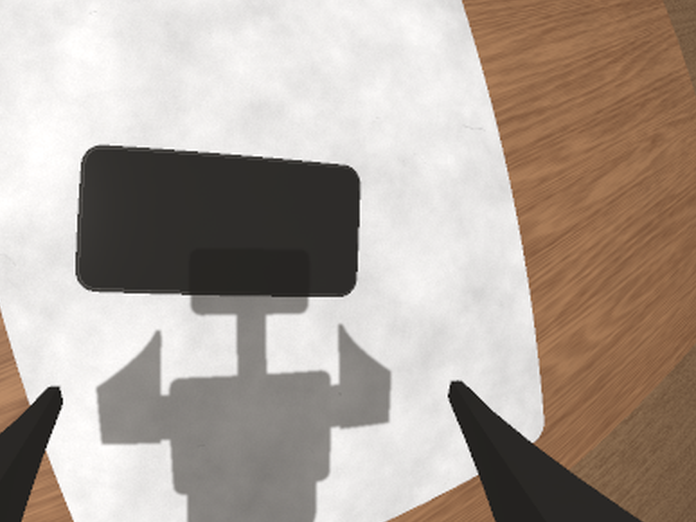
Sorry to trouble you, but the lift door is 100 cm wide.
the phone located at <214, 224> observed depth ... 28 cm.
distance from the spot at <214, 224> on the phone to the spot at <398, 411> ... 16.5 cm.
